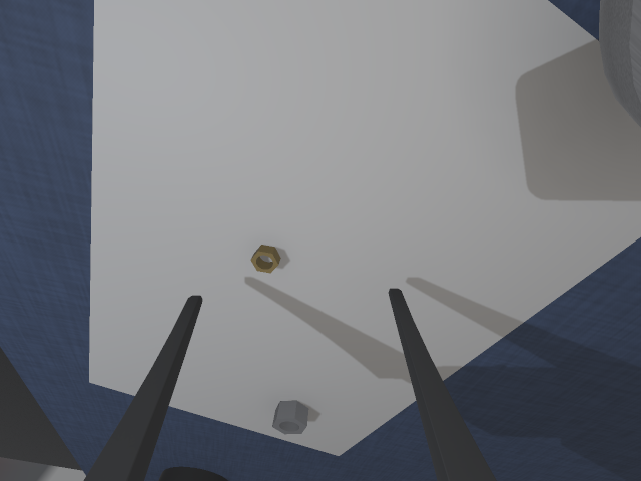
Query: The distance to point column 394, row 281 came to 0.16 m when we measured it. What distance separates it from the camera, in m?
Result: 0.16 m
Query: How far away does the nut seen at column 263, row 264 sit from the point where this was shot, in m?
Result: 0.16 m
